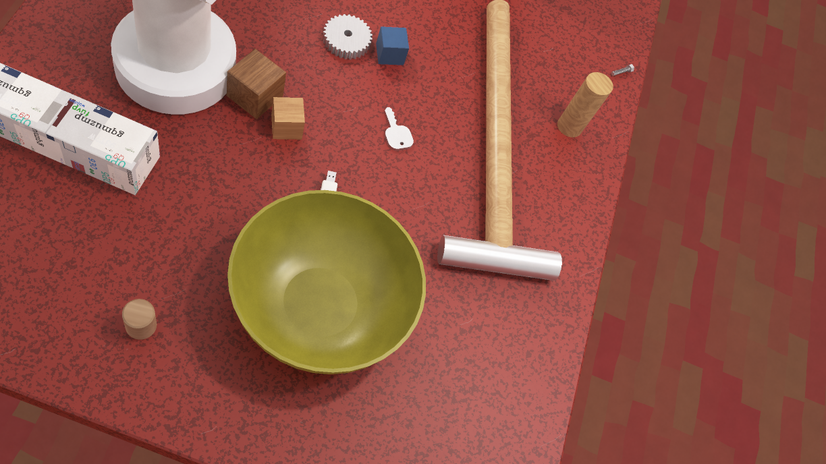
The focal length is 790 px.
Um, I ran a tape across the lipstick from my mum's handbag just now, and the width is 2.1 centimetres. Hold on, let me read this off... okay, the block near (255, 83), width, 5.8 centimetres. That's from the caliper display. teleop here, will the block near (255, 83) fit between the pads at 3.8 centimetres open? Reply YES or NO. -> NO
